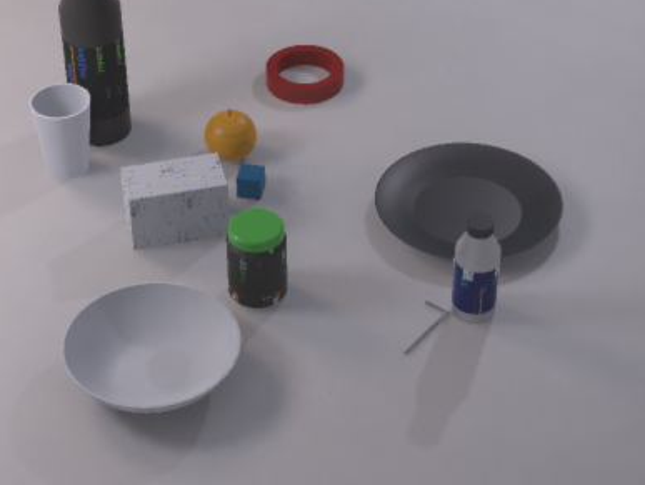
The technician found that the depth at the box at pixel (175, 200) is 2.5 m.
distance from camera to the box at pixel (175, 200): 2.5 m
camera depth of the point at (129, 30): 3 m
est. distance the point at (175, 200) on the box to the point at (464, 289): 0.5 m
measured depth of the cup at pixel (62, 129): 2.6 m
